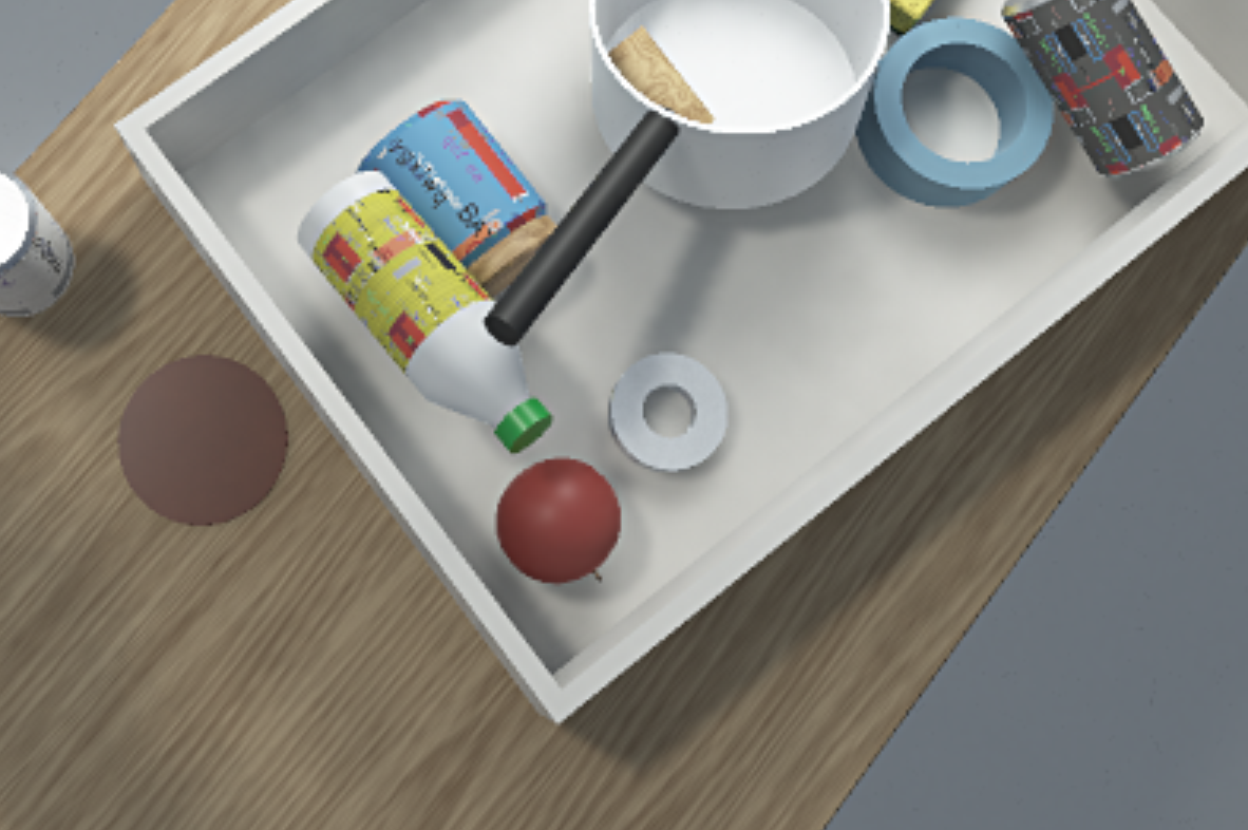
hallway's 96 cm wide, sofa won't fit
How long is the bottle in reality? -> About 17.9 cm
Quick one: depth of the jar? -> About 98.5 cm
